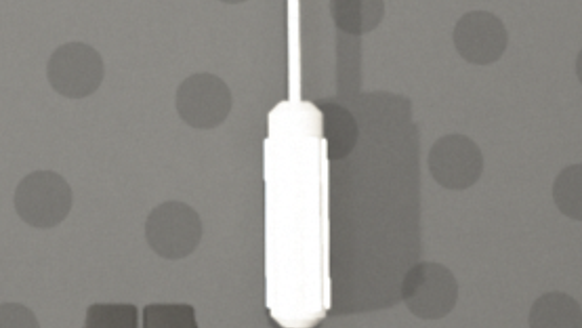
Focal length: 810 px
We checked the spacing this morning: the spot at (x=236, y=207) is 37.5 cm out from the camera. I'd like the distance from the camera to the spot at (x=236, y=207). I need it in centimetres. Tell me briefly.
37.5 cm from the camera.

